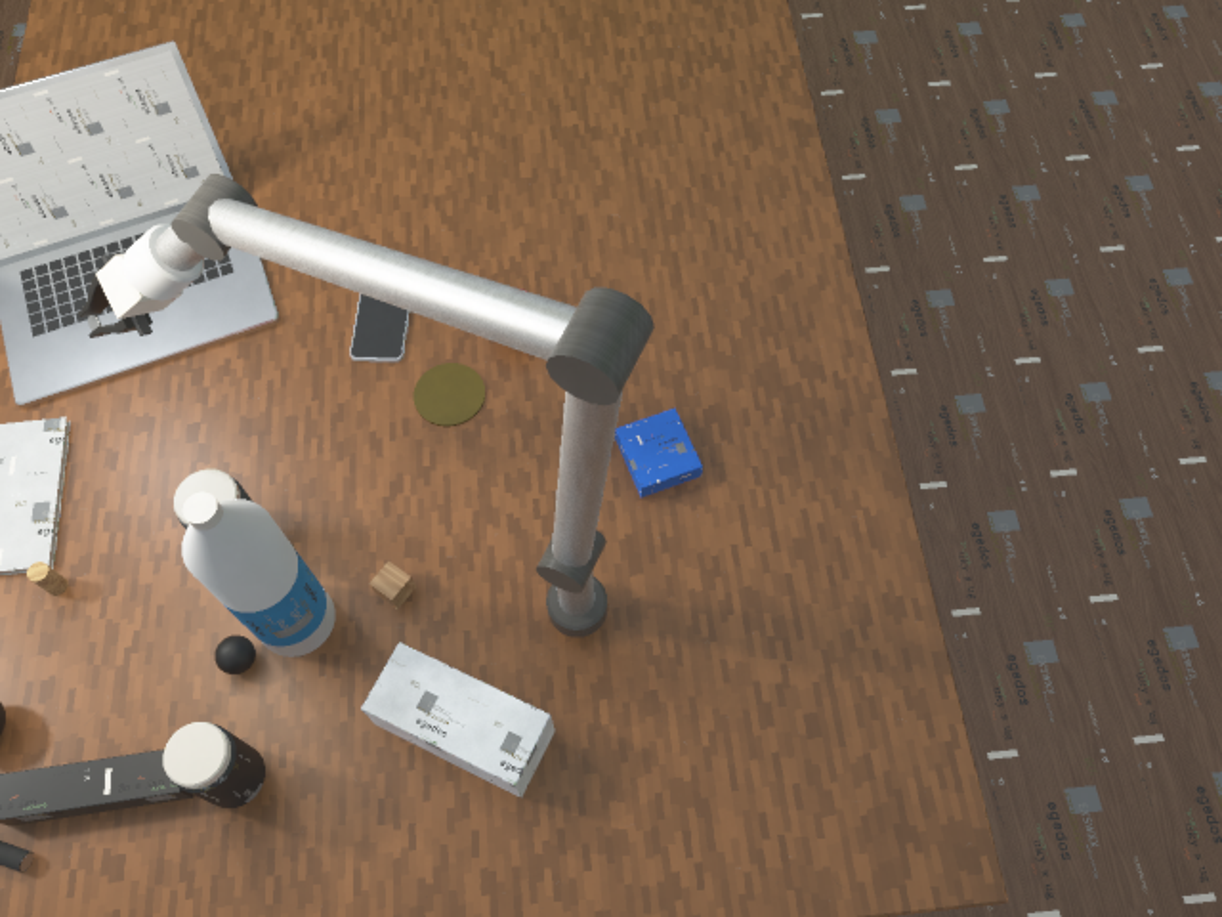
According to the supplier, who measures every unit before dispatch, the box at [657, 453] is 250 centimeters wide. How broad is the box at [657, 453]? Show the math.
250 centimeters can't be right, so I'll go by the picture.
Depth ≈ 128.2 cm
Opposite edges: (629, 465), (688, 439)
Size in the image = √((688 - 629)² + (465 - 439)²) = 64 px
Focal length ≈ 1080 px
Actual size = depth × size in the image / focal length = 128.2 × 64 / 1080 = 7.6 cm
